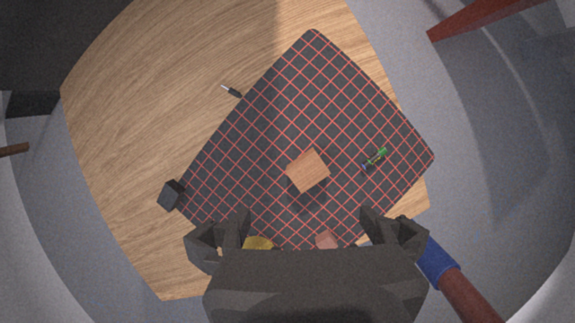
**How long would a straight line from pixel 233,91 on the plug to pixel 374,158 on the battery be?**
Straight-line distance, pixel 233,91 on the plug to pixel 374,158 on the battery: 0.259 m.

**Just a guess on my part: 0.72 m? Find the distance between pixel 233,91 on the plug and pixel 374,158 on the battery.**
From pixel 233,91 on the plug to pixel 374,158 on the battery it is 0.259 m.

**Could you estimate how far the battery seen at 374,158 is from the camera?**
Seen from the camera, the battery seen at 374,158 lies at a depth of 0.34 m.

